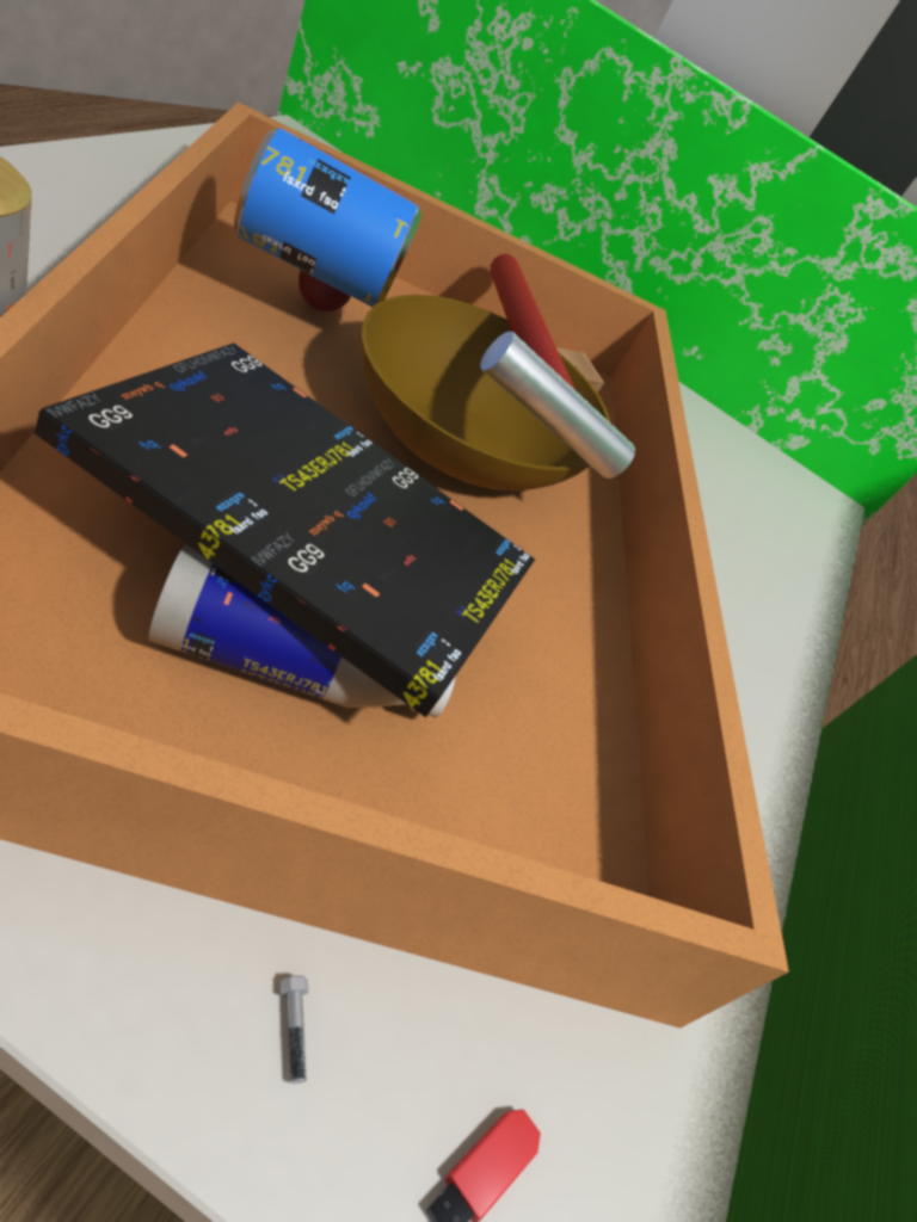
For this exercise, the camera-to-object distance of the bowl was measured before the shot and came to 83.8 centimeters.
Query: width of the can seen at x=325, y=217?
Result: 9.3 centimeters wide.
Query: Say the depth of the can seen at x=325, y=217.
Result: Depth: 70.1 centimeters.
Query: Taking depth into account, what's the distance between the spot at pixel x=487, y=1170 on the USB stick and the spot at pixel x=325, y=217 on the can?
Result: I get 68.1 centimeters.
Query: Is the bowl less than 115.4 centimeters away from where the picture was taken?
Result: Yes
